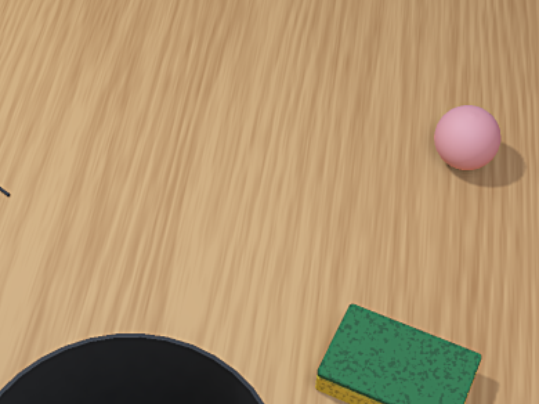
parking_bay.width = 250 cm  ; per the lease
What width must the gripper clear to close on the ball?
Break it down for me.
Depth ~ 93.3 cm
Edges: (434, 137), (499, 137)
Span in the image = 499 - 434 = 65 px
Focal length ~ 1090 px
True span = depth * span in the image / focal length = 93.3 * 65 / 1090 = 5.6 cm
